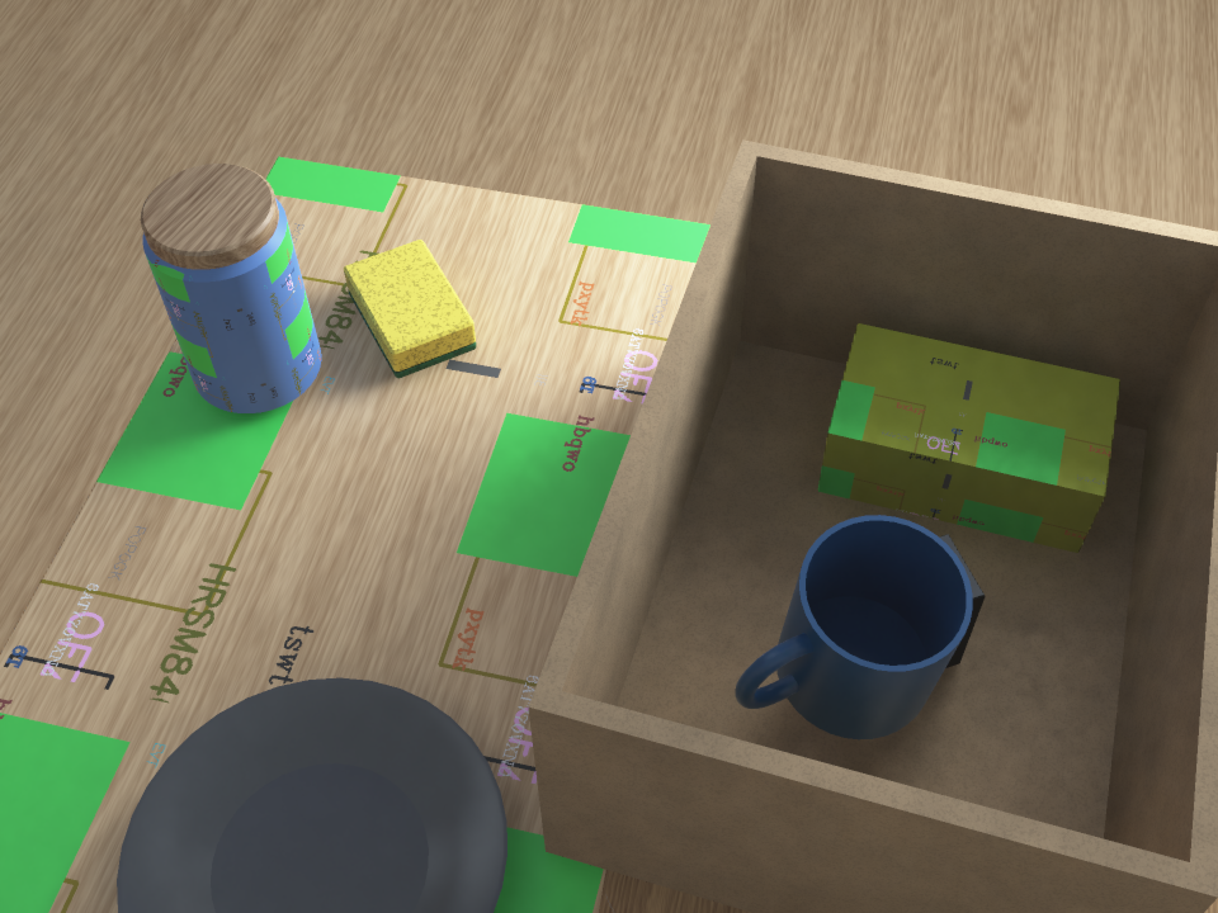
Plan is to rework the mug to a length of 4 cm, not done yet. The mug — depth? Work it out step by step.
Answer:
True size ≈ 11.7 cm
Edges: (814, 725), (922, 526)
Size in pixels = √((922 − 814)² + (725 − 526)²) = 226 px
Focal length ≈ 1440 px
Depth = focal length × true size ÷ size in pixels = 1440 × 11.7 ÷ 226 = 74.5 cm
